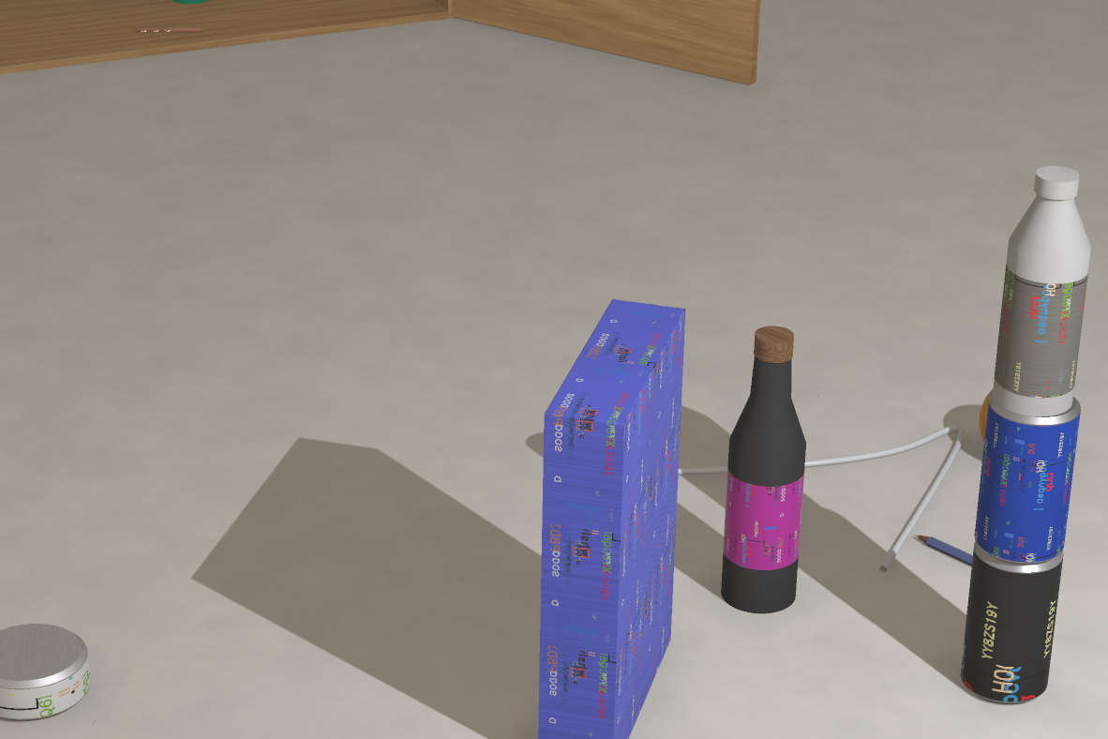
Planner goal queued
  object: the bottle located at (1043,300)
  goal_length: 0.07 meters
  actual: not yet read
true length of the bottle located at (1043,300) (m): 0.18
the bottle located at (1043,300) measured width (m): 0.06
